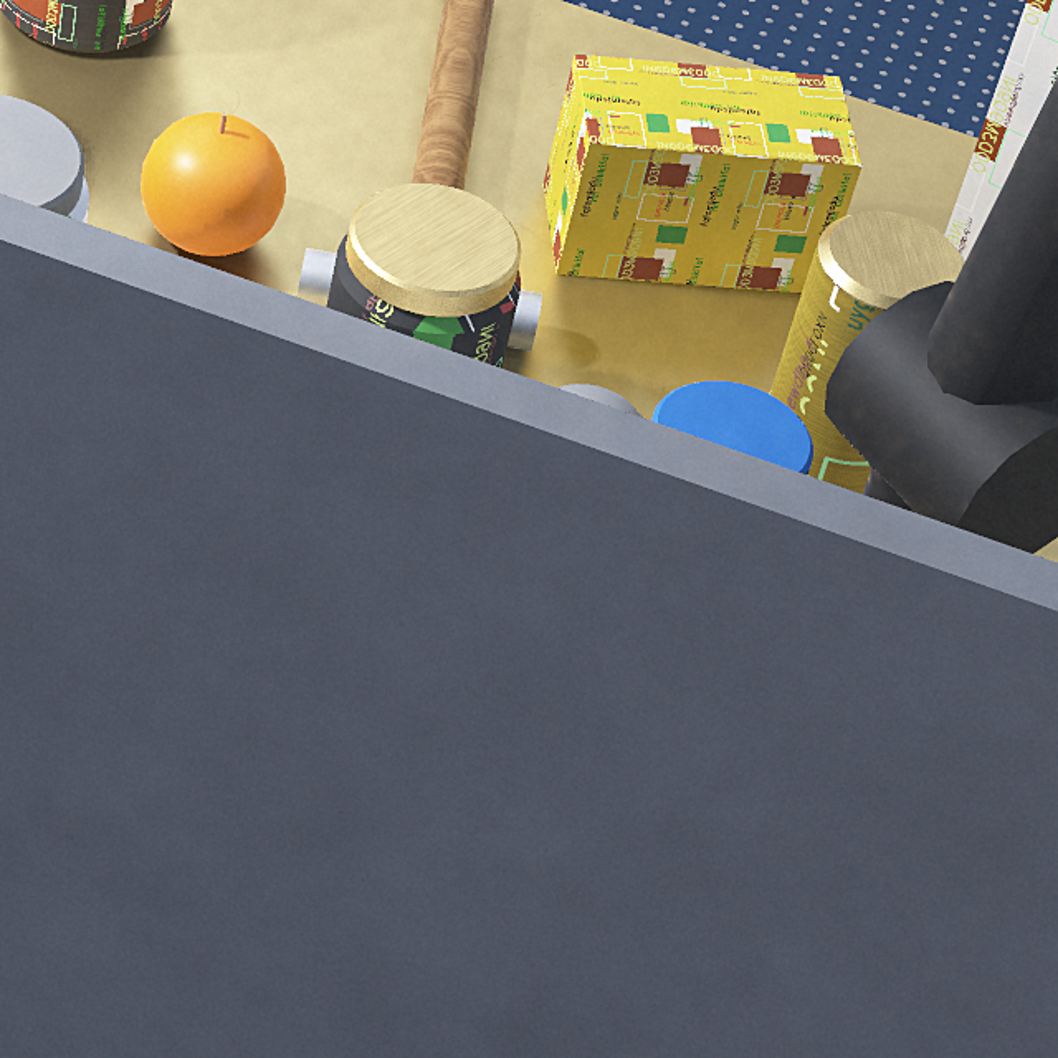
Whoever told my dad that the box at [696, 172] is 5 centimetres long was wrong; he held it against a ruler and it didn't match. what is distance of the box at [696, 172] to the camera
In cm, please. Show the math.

Actual size ≈ 14.5 cm
Edge pixels: (549, 162), (854, 188)
Size in pixels = √((854 - 549)² + (188 - 162)²) = 306 px
Focal length ≈ 3500 px
Distance from the camera = focal length · actual size / size in pixels = 3500 · 14.5 / 306 = 165.8 cm
